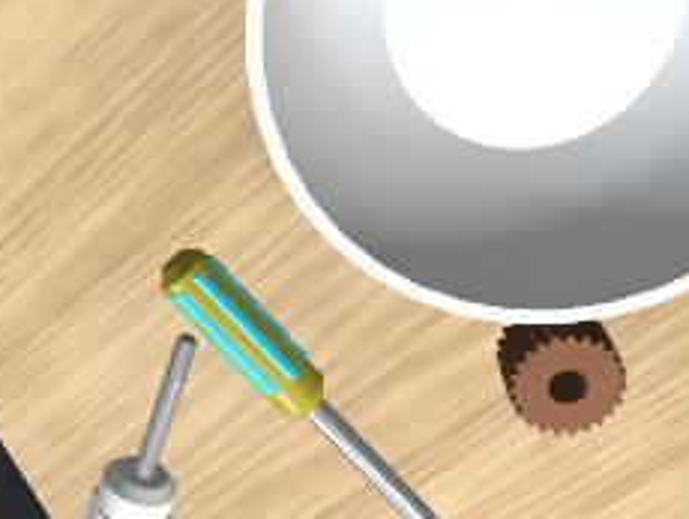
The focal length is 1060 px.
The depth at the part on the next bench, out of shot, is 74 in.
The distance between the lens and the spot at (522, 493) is 11 in.
